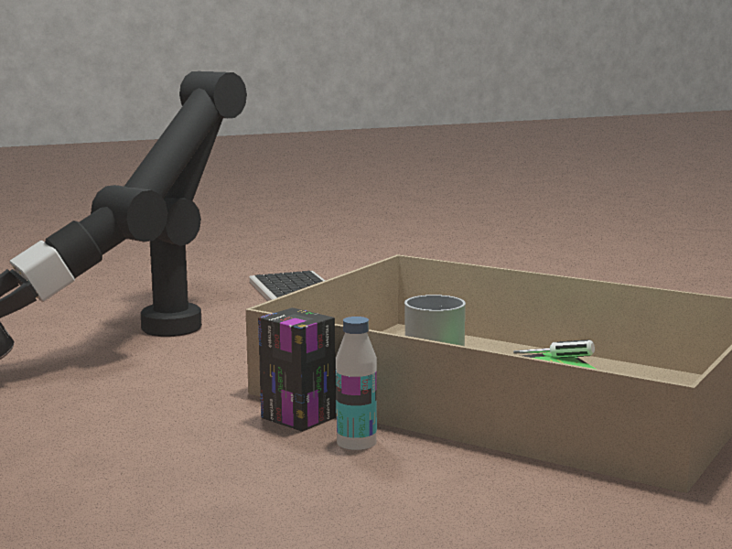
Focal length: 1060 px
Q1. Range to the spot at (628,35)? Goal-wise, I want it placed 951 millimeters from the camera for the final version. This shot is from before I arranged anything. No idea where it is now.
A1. 5535 millimeters

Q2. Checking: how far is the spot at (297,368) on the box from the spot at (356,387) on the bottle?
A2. 94 millimeters

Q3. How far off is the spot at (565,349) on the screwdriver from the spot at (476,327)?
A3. 238 millimeters

